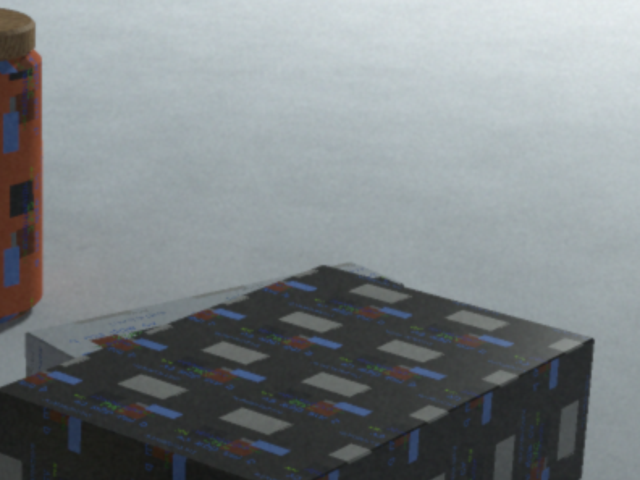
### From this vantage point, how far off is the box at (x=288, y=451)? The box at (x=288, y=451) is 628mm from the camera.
That's 628mm.

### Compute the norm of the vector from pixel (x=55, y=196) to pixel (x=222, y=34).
Straight line: 414mm.

